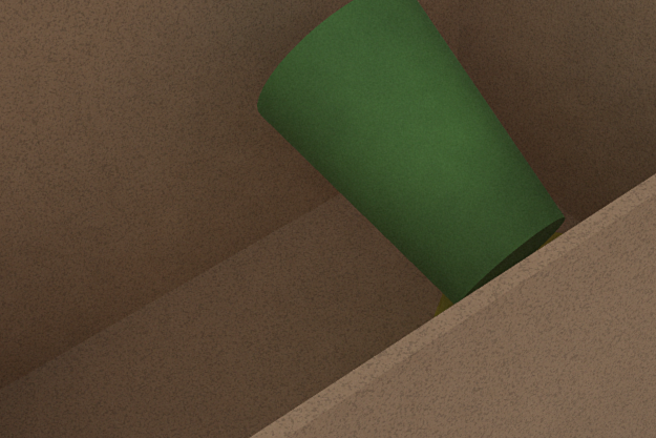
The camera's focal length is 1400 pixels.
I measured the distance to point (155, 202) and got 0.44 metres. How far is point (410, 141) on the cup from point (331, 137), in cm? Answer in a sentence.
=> It comes to 2.3 centimeters.
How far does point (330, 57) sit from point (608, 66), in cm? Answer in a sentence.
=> I get 9.9 centimeters.
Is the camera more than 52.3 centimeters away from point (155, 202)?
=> No
